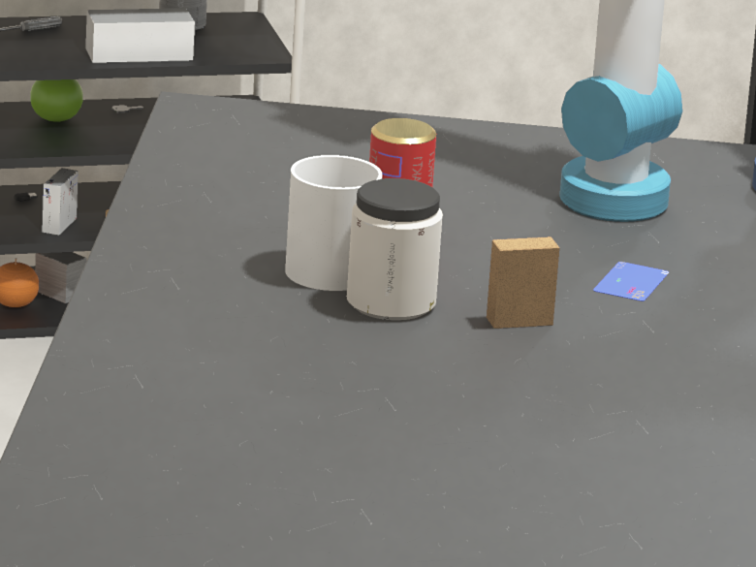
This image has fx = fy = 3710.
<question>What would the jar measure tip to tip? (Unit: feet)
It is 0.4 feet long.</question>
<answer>0.4</answer>
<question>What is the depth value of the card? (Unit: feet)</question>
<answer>10.8</answer>
